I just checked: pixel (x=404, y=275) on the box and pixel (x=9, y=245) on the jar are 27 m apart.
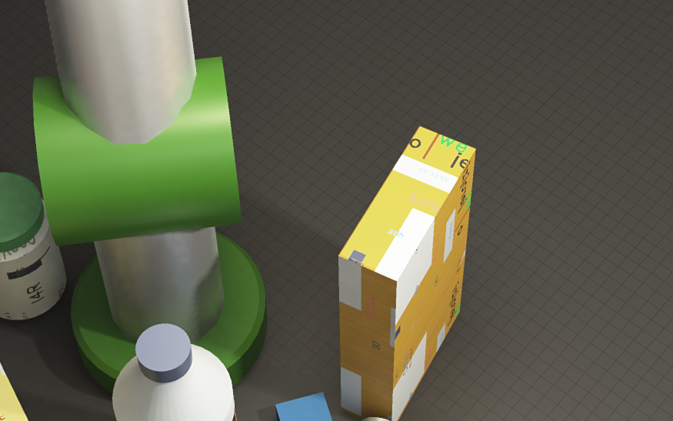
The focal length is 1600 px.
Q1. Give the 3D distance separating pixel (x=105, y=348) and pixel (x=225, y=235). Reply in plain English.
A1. About 13.7 centimetres apart.

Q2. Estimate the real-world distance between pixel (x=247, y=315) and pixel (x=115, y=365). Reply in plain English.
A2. approx 9.1 centimetres

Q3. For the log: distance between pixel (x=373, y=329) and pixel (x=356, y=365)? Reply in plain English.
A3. Around 5.4 centimetres, point to point.

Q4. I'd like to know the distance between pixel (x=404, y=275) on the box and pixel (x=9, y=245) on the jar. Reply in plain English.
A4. About 27.3 centimetres, going by the photo. Is 27 m a typo?

